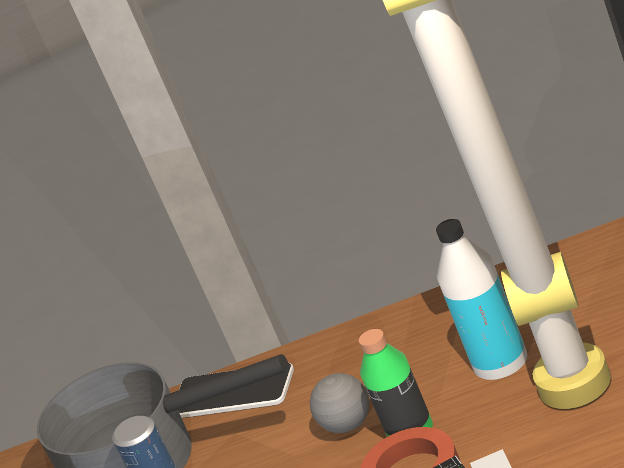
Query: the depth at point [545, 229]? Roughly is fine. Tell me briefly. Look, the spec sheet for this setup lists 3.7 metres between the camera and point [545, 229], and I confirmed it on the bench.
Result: The stated value is 3.7 metres.
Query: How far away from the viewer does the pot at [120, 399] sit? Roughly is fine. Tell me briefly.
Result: 2.4 metres.
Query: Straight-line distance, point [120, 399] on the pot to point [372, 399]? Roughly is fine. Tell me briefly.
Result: It comes to 0.3 metres.
